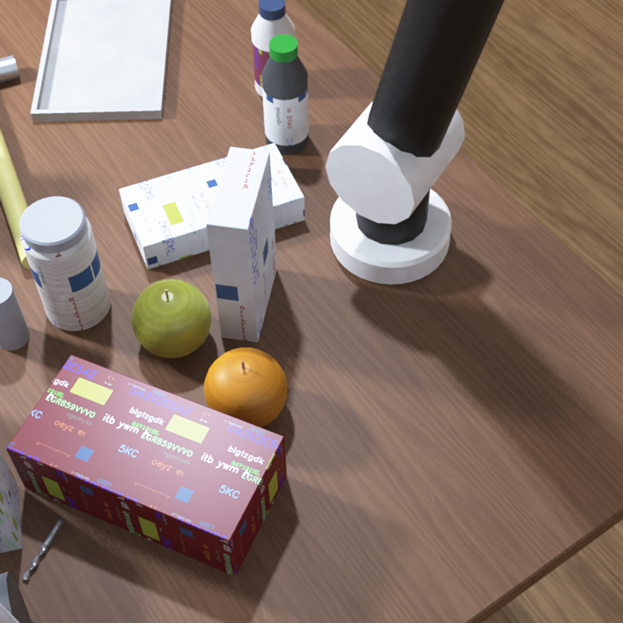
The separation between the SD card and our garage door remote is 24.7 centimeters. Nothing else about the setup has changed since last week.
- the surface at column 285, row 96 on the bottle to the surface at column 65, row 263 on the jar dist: 31.8 centimeters
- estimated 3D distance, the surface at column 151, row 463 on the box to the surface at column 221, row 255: 19.6 centimeters
